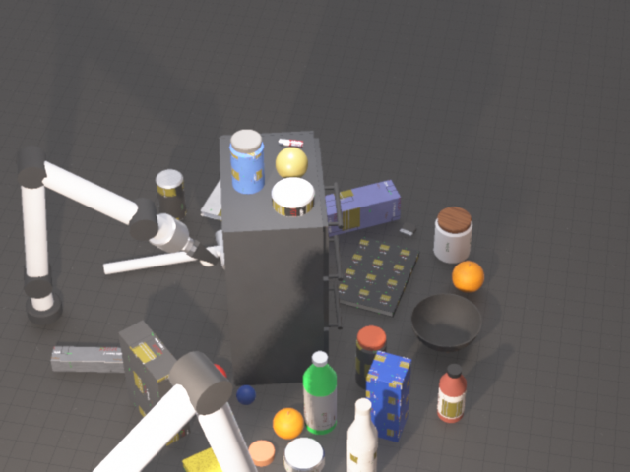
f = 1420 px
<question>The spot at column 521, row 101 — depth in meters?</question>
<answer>3.79 metres</answer>
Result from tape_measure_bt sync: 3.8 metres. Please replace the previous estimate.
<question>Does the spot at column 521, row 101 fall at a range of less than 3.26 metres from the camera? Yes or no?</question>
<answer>no</answer>
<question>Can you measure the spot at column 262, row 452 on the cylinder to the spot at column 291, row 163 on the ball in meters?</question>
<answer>0.62 metres</answer>
